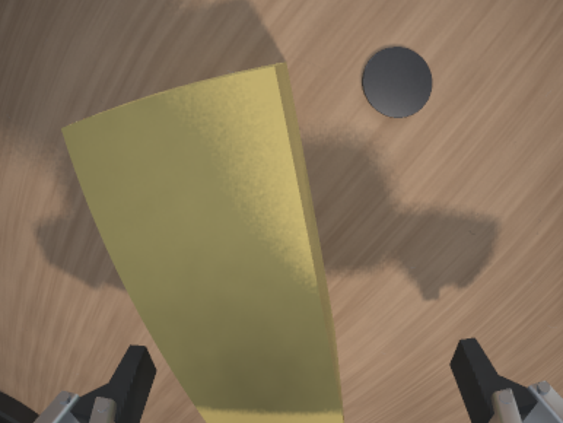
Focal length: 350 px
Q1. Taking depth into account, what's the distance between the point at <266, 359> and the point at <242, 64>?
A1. ~8.2 cm

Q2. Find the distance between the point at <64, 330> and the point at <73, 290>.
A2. ~3.4 cm

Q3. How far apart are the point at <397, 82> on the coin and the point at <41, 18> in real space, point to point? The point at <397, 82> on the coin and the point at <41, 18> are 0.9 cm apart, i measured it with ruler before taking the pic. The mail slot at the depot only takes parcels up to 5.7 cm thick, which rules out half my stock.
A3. I think there's been a mix-up: it looks like 12.3 cm, not 0.9 cm.

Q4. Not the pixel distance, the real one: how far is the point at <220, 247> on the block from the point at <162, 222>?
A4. I'd say 1.3 cm.

